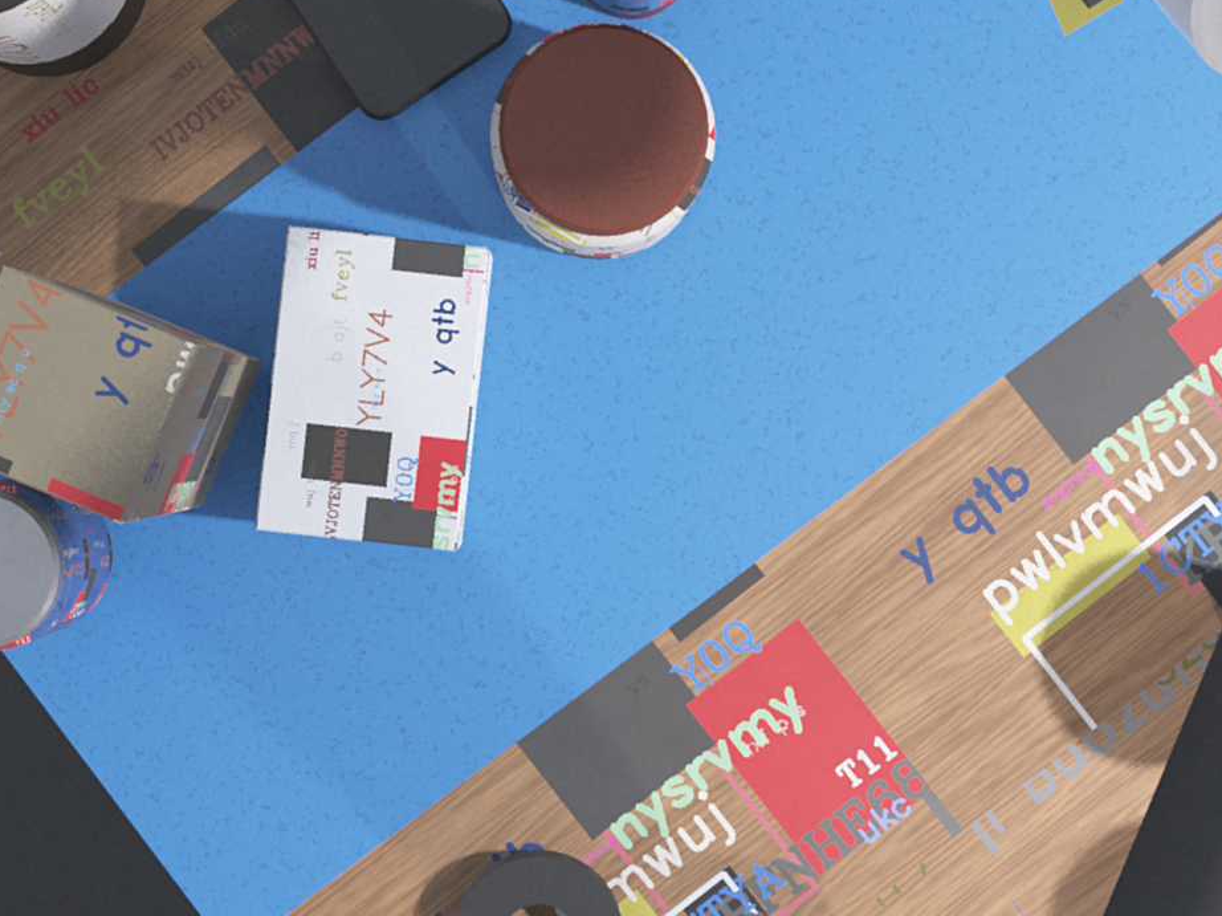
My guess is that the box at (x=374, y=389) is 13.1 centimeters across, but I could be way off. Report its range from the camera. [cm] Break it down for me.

Real size ≈ 8.1 cm
Edge pixels: (271, 377), (475, 399)
Size in pixels = sqrt((475 - 271)^2 + (399 - 377)^2) = 205 px
Focal length ≈ 2610 px
Depth = focal length * real size / size in pixels = 2610 * 8.1 / 205 = 103.1 cm
